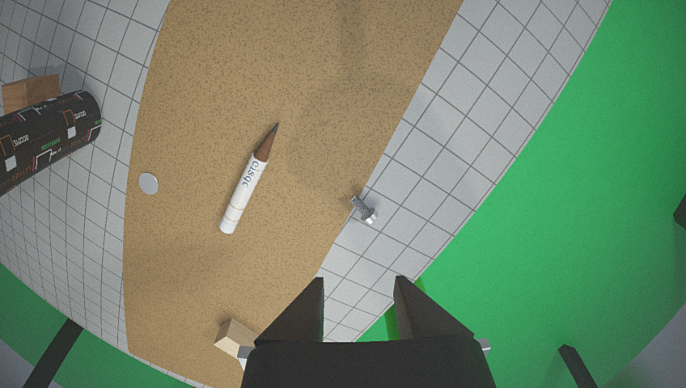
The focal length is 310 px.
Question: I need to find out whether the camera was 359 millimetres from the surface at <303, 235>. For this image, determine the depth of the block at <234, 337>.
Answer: 312 millimetres

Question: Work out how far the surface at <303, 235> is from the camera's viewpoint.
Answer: 280 millimetres

